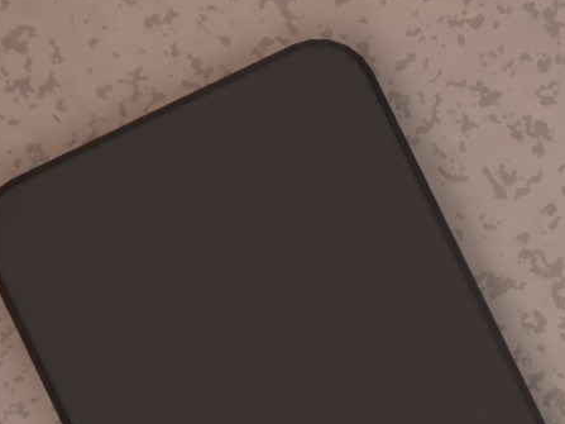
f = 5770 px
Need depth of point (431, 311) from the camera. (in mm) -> 961
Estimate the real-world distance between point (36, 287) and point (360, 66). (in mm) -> 66
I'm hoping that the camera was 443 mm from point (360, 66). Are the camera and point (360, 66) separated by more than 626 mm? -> yes
